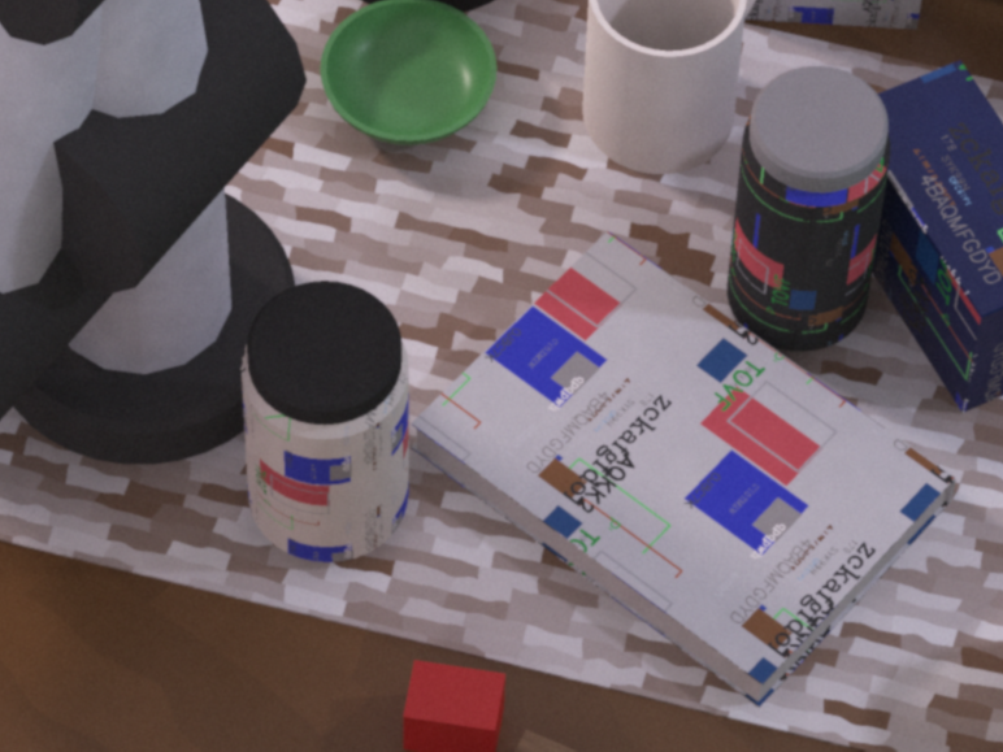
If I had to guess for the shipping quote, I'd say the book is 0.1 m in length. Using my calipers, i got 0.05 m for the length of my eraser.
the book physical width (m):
0.14
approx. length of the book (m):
0.21
